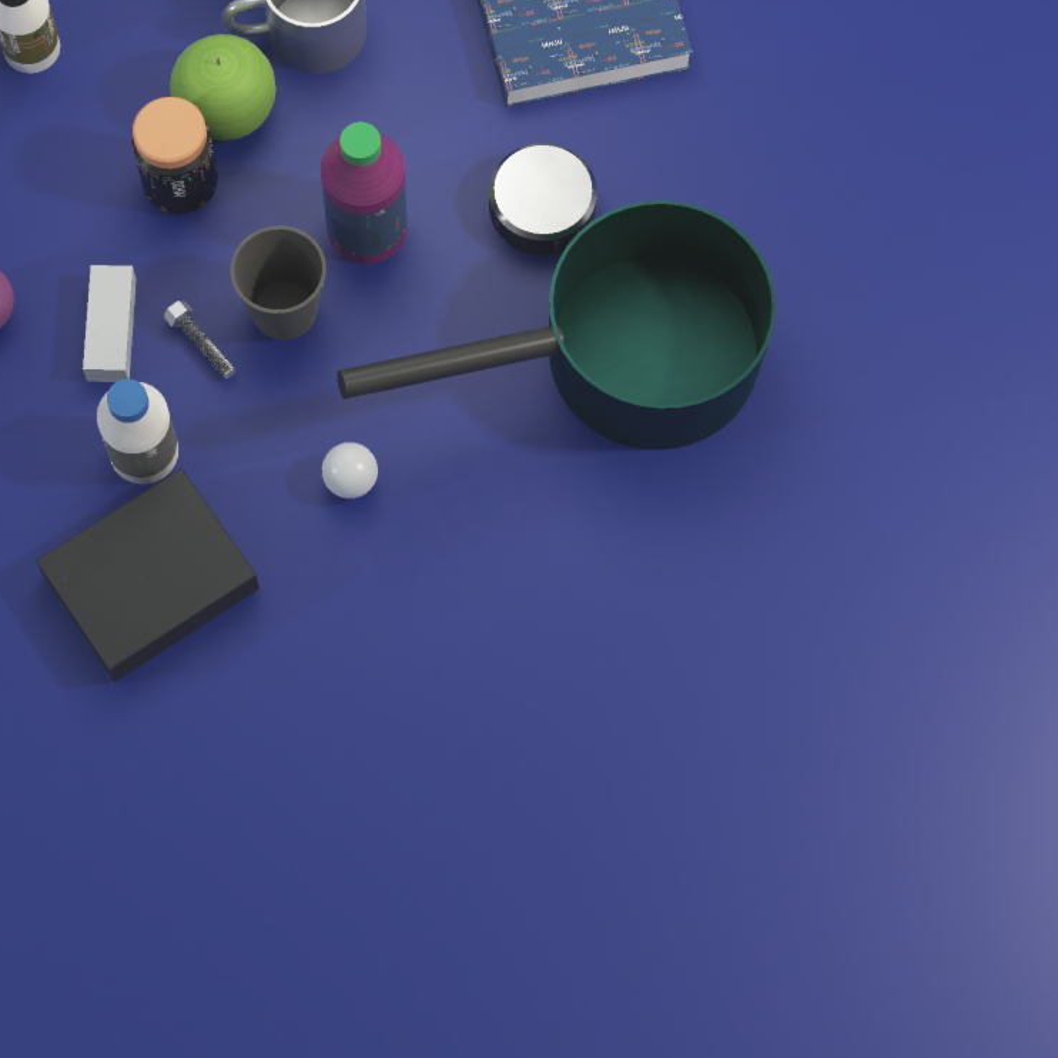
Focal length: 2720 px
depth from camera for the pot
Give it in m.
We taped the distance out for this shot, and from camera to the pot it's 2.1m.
2.1m
